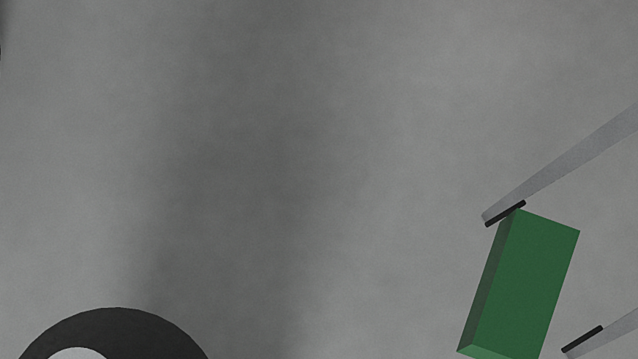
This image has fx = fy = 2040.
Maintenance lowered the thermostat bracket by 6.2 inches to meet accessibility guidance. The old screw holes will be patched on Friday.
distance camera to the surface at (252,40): 42.1 inches.
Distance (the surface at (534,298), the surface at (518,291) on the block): 0.3 inches.
